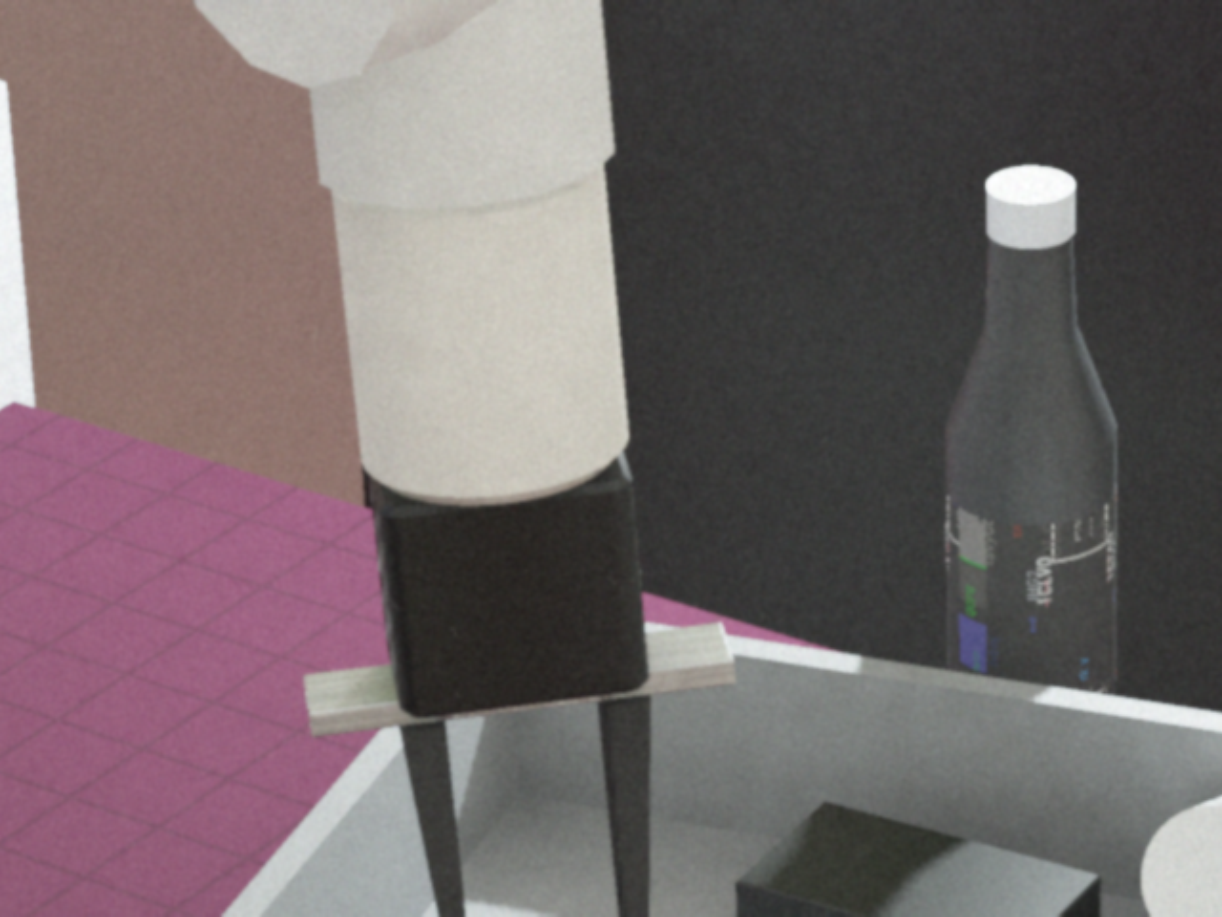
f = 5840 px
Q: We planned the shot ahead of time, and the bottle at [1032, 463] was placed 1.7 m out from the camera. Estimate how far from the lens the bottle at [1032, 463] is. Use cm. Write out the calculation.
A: Distance = 170.0 cm (from the question)
So the depth is 170.0 cm.
